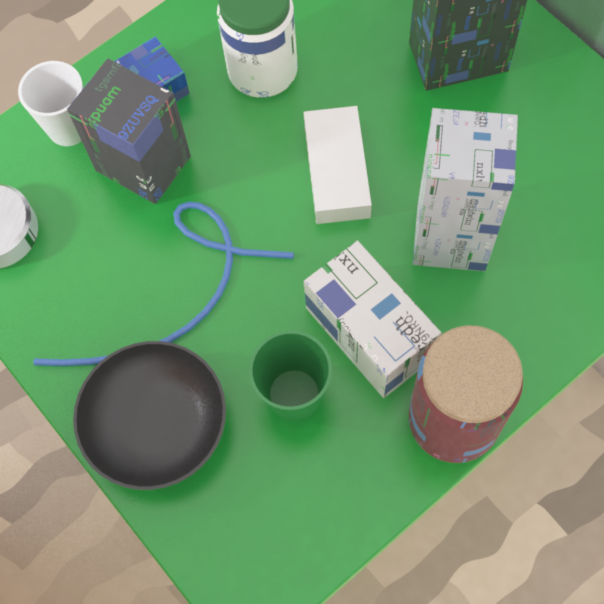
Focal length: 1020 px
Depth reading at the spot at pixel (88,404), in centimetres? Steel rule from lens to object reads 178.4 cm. 178.4
